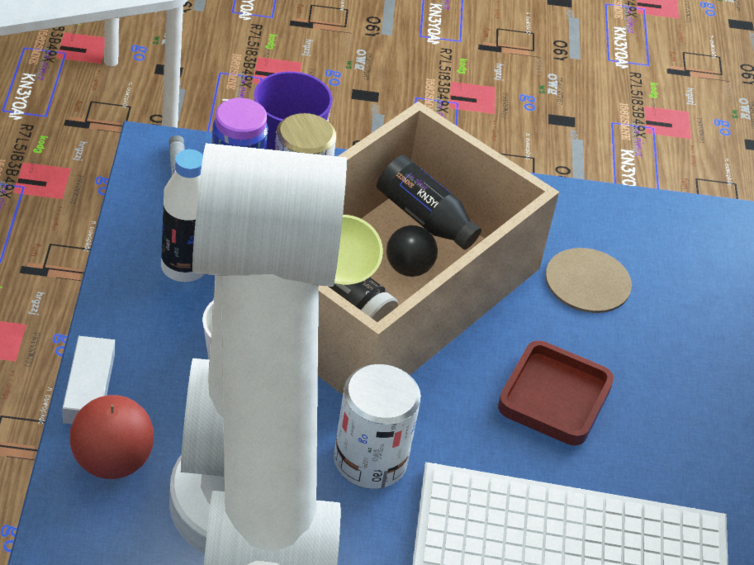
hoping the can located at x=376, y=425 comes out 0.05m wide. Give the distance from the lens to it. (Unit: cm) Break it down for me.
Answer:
Actual size ≈ 7.2 cm
Edges: (339, 419), (413, 434)
Size in pixels = √((413 - 339)² + (434 - 419)²) = 76 px
Focal length ≈ 1740 px
Distance = focal length × actual size / size in pixels = 1740 × 7.2 / 76 = 164.8 cm
